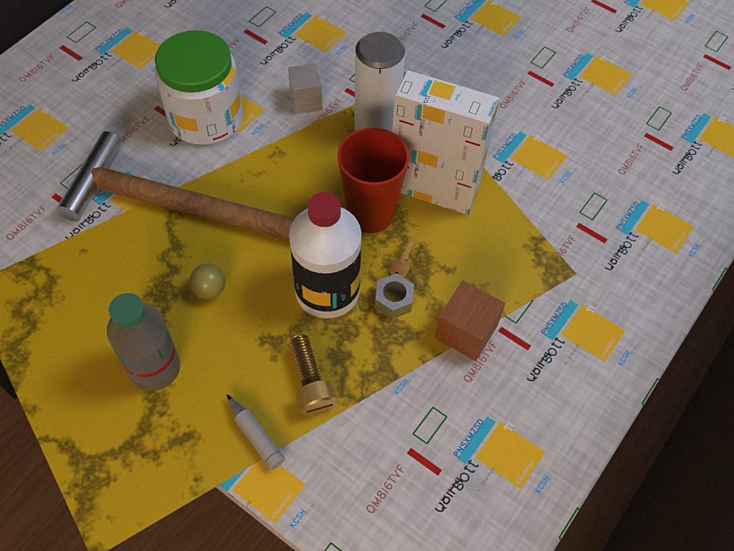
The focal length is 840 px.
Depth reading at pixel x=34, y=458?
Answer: roughly 1532 mm
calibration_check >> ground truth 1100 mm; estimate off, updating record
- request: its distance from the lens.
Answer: 1100 mm
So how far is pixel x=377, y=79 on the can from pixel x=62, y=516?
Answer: roughly 731 mm
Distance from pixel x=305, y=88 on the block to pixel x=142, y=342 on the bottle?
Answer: roughly 275 mm
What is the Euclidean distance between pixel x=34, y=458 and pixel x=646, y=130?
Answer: roughly 851 mm
